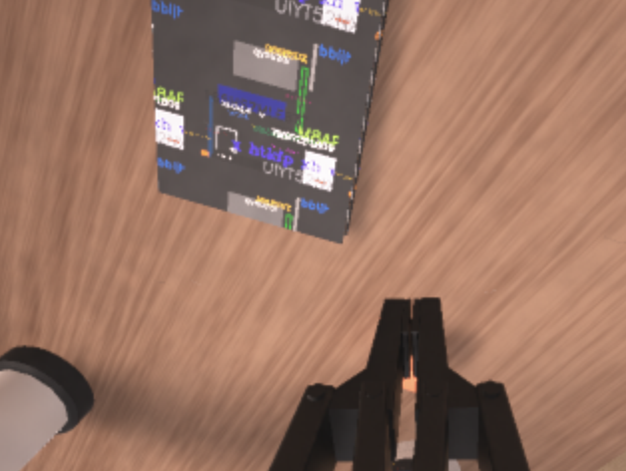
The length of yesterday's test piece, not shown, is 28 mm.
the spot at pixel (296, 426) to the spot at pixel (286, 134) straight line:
182 mm
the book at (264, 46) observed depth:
244 mm
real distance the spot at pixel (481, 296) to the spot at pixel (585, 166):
113 mm
